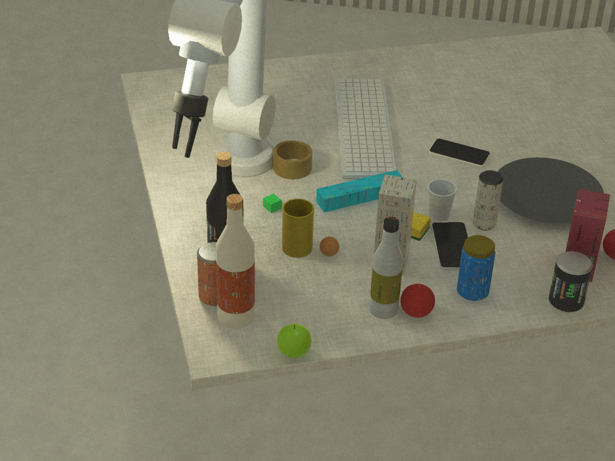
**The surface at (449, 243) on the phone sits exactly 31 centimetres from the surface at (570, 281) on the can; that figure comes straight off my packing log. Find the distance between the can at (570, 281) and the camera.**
The depth is 243 centimetres.

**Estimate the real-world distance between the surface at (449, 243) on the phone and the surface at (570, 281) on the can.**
Using the given value, 31 centimetres.

